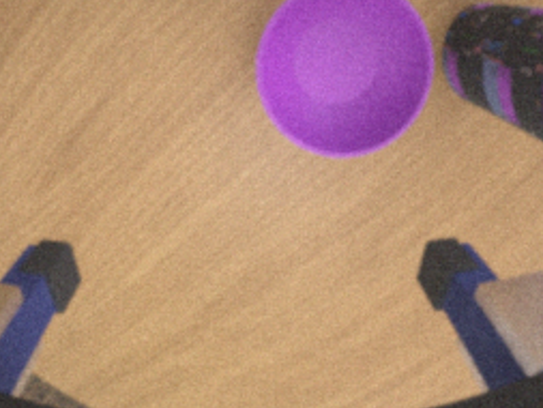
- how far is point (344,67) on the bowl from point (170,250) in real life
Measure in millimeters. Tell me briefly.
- Close to 187 mm.
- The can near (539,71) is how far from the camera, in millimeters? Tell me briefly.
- About 132 mm.
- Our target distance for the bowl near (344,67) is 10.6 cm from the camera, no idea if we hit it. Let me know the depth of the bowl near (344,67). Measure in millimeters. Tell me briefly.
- It's 220 mm away.
